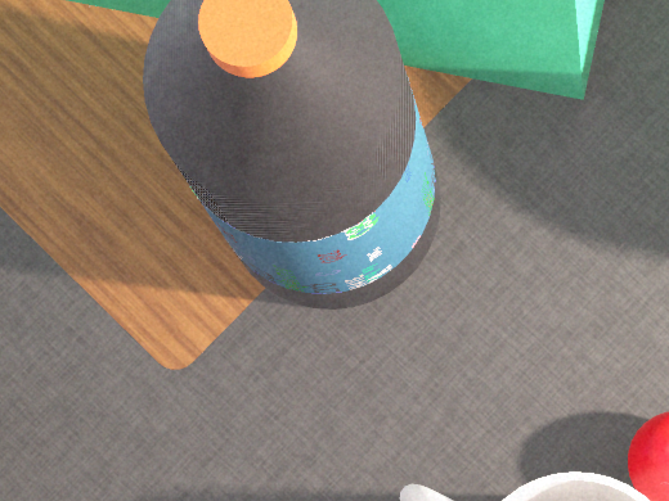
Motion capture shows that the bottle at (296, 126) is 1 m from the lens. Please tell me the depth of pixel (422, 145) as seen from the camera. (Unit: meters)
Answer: 1.128 m
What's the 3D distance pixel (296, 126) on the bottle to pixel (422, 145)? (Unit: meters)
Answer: 0.134 m
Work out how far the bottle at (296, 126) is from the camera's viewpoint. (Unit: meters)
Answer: 1 m
